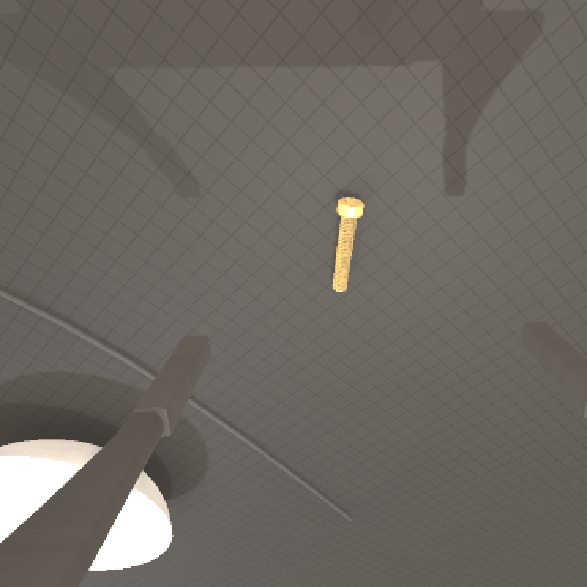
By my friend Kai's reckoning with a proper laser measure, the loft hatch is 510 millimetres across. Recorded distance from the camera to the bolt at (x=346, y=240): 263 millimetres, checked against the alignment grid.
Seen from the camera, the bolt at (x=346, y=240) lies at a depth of 263 millimetres.
